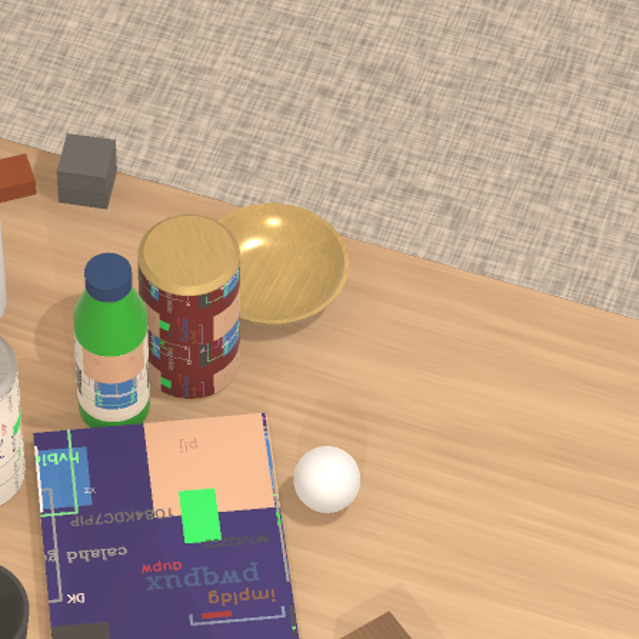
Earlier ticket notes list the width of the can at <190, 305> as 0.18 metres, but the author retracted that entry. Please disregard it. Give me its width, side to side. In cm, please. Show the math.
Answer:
Distance: about 228.1 cm
Edges: (146, 306), (239, 306)
Span in the image = 239 - 146 = 93 px
Focal length: about 3530 px
True span = distance * span in the image / focal length = 228.1 * 93 / 3530 = 6.0 cm
